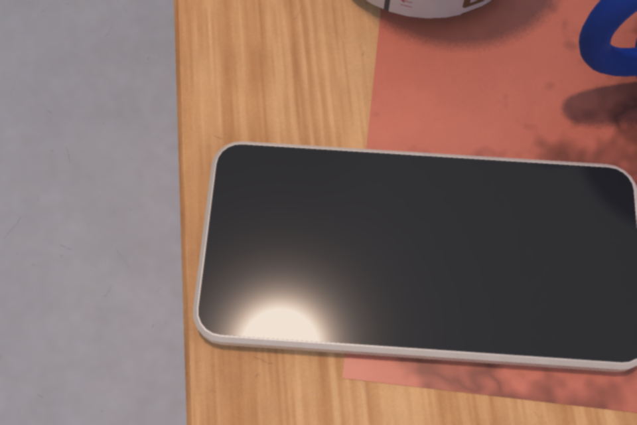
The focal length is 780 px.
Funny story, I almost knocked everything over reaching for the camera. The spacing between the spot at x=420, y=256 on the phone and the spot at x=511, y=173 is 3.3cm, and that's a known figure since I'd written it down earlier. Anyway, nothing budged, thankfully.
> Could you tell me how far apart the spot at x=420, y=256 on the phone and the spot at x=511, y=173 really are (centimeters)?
Straight line: 3.3 centimetres.
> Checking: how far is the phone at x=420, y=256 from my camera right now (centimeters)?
That's 19.2 centimetres.
